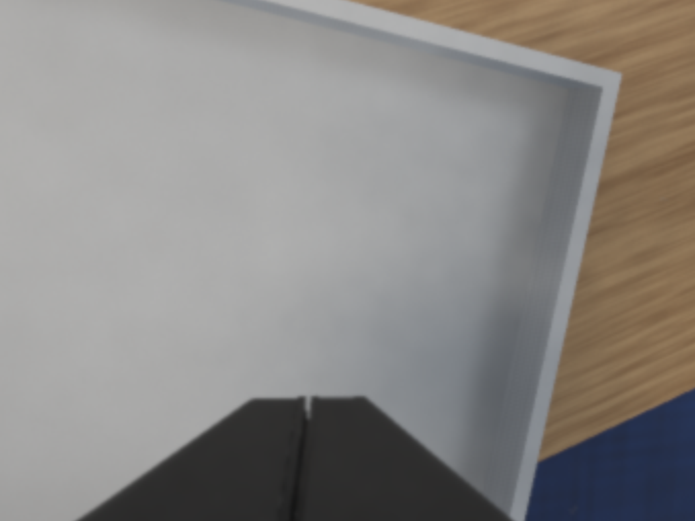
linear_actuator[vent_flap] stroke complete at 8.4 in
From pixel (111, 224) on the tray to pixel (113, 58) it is 1.6 in.
